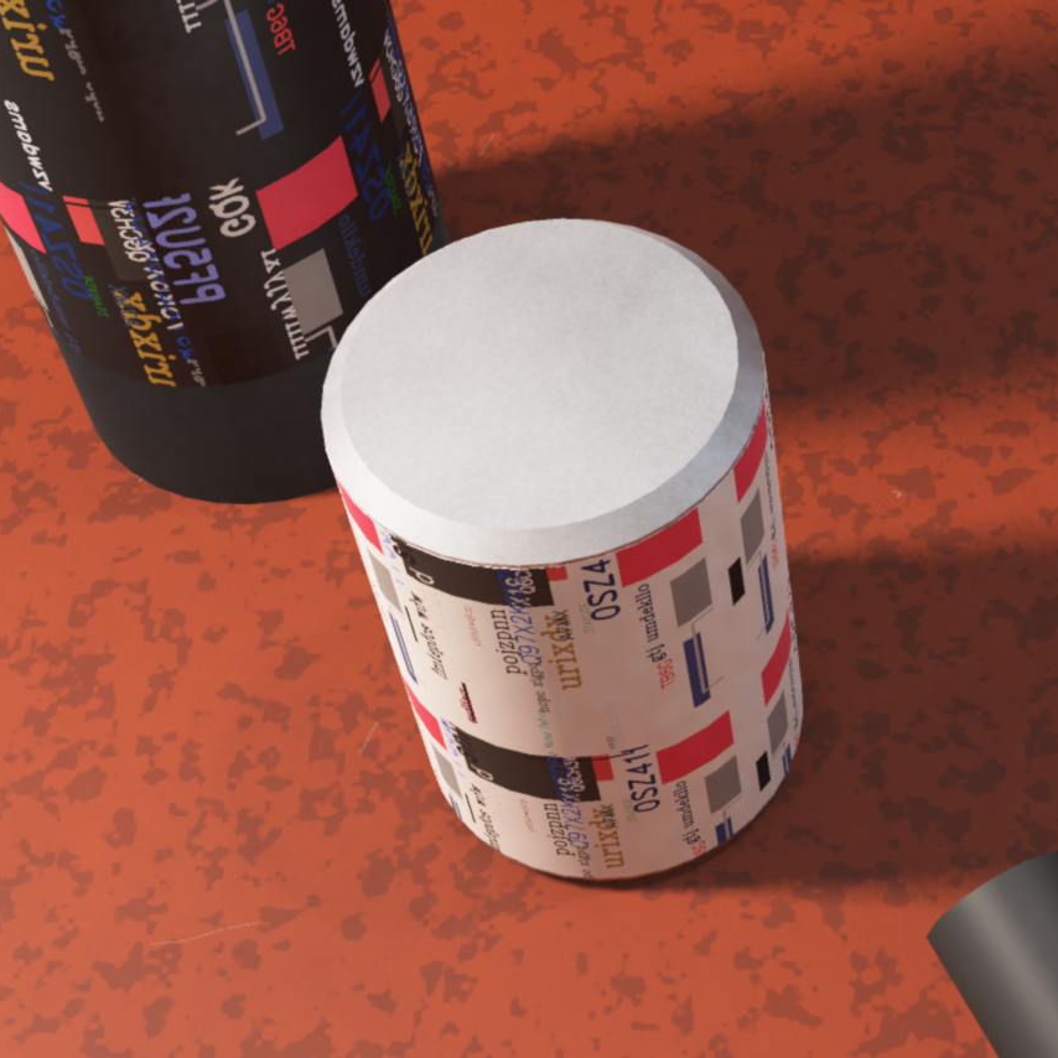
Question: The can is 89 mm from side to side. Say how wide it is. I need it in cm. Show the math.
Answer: True size = 8.9 cm (your figure)
No estimate is needed, so the answer is 8.9 cm.
